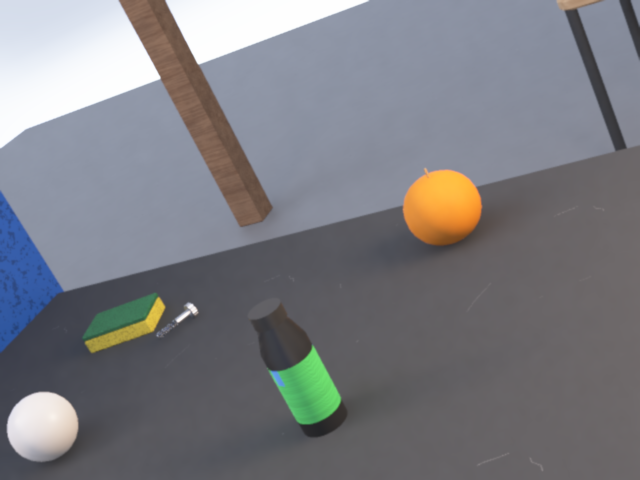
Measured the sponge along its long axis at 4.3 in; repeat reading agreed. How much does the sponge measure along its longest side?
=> 4.3 in
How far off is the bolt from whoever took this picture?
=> 49.1 in
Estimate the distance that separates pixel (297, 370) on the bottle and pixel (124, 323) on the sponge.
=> 18.1 in
